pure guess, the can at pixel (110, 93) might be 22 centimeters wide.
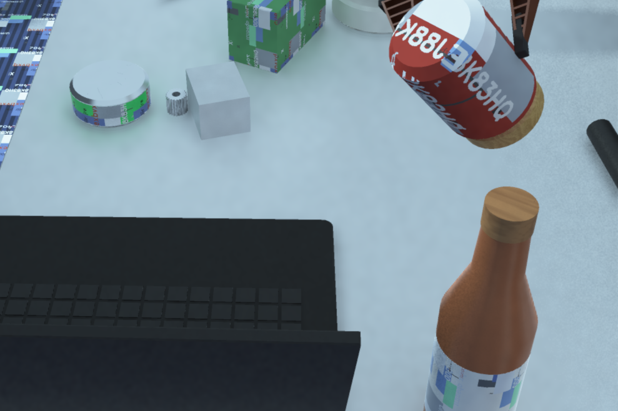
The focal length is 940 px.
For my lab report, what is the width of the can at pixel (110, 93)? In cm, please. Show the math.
Depth ~ 98.4 cm
Edge pixels: (71, 100), (149, 87)
Size in the image = sqrt((149 - 71)**2 + (100 - 87)**2) = 79 px
True size = depth * size in the image / focal length = 98.4 * 79 / 940 = 8.3 cm
